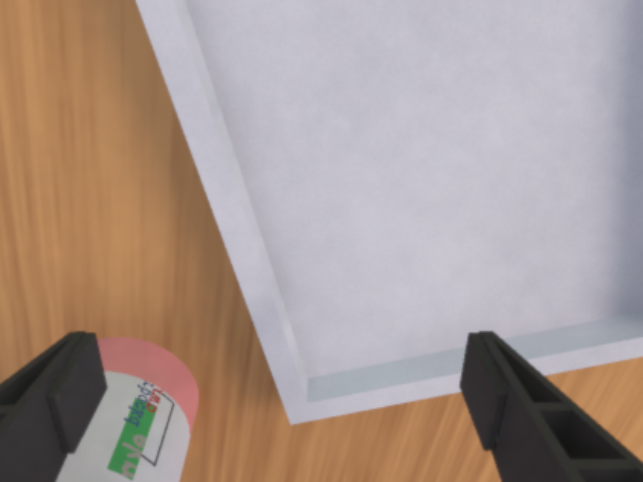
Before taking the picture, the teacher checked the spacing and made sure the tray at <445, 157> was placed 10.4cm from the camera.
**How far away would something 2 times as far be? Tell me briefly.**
Going by the figure you gave, it's 20.8cm.

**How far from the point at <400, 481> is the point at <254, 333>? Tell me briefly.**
Straight line: 6.6cm.

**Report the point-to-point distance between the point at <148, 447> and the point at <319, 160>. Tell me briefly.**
Straight line: 6.6cm.

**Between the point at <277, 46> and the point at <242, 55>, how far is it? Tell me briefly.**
0.7cm

